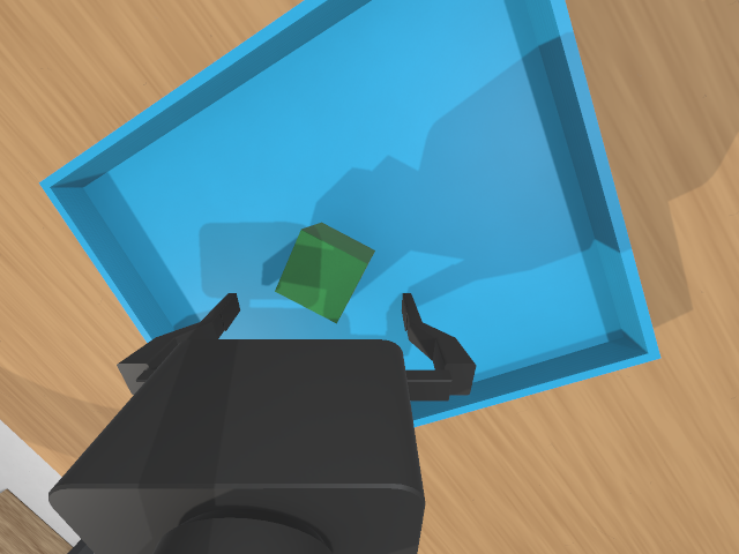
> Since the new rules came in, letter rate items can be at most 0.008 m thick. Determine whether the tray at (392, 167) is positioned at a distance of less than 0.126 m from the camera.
no
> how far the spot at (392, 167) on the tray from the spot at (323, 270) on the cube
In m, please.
0.066 m
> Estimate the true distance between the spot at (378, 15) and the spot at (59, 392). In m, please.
0.345 m
